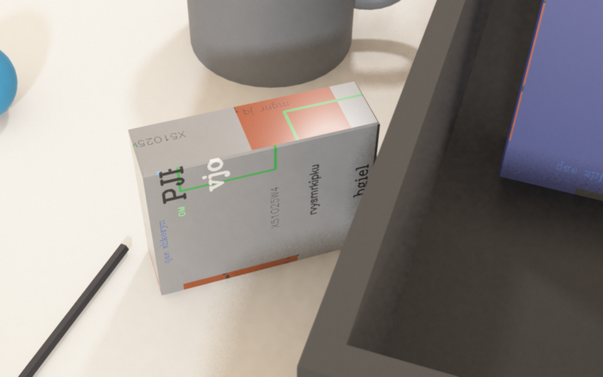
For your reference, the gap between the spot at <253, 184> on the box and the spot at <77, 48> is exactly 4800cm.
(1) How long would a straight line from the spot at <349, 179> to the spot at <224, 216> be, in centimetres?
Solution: 5.3cm.
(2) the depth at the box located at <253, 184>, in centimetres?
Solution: 35cm.
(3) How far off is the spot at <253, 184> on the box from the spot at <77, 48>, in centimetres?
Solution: About 19cm, going by the photo. Is 4800cm a typo?
